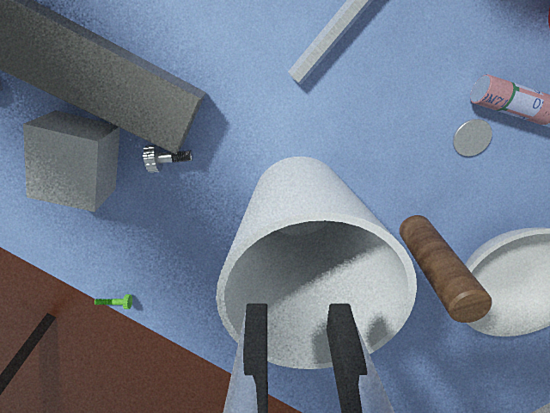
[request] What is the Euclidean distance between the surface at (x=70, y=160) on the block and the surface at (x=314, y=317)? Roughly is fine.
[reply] Approximately 14 centimeters.
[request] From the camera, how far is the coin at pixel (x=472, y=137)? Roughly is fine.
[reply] 19 centimeters, roughly.
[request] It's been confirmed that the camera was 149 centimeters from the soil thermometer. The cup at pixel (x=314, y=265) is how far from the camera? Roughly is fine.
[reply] The camera is 20 centimeters from the cup at pixel (x=314, y=265).
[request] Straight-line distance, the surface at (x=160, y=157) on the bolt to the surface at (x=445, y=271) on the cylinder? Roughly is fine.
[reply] Close to 15 centimeters.
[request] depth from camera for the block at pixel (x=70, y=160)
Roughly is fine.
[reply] 17 centimeters from the camera.
